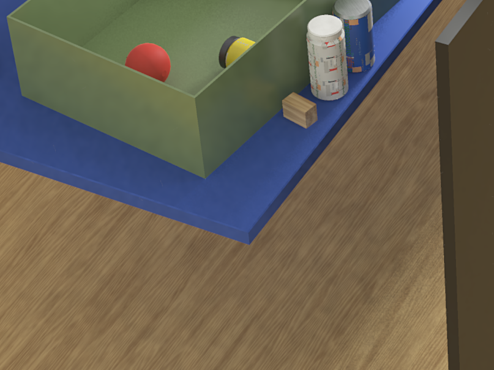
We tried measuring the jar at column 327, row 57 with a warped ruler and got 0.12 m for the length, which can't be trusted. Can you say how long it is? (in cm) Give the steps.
Depth ≈ 370.3 cm
Edges: (324, 15), (330, 100)
Size in pixels = √((330 - 324)² + (100 - 15)²) = 85 px
Focal length ≈ 2240 px
Real size = depth · size in pixels / focal length = 370.3 · 85 / 2240 = 14.1 cm
